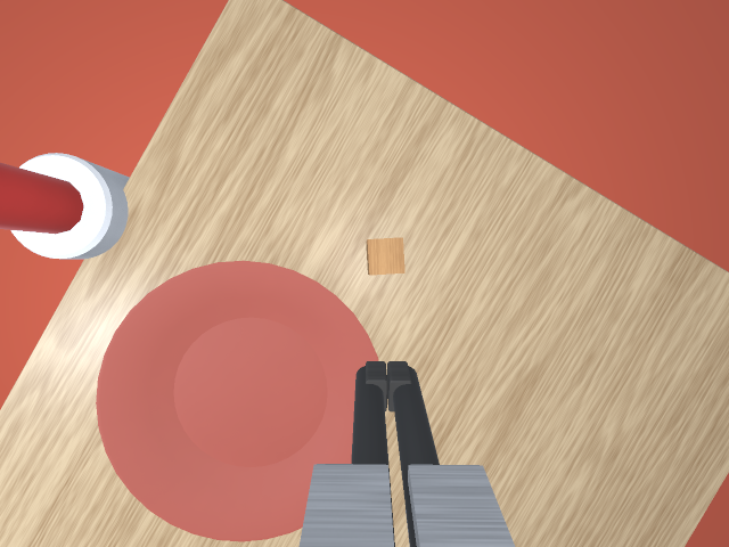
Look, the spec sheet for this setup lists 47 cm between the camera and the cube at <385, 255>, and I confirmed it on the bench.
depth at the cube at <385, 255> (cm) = 47
